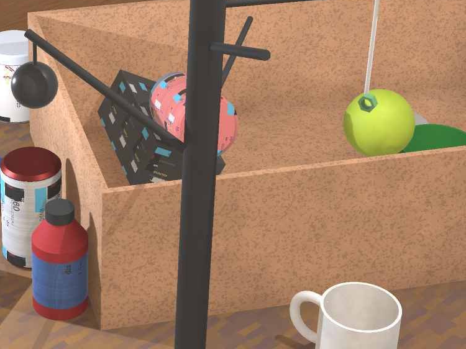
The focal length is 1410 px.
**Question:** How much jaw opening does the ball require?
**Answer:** My estimate is 4.1 cm.

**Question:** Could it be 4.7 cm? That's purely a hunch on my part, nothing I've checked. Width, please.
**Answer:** About 4.1 cm across.

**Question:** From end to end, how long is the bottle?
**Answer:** Around 13.1 cm, longest side.

